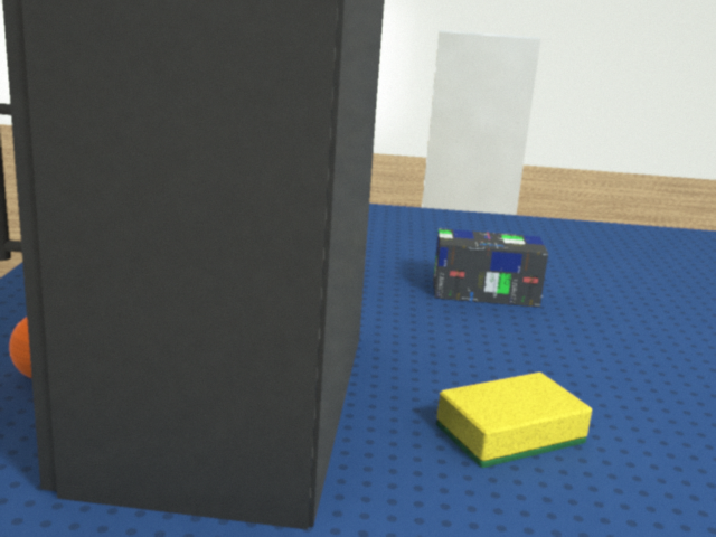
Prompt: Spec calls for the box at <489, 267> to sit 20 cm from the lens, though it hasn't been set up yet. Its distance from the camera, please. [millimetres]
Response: 987 mm

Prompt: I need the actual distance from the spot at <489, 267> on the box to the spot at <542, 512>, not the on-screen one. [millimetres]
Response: 420 mm

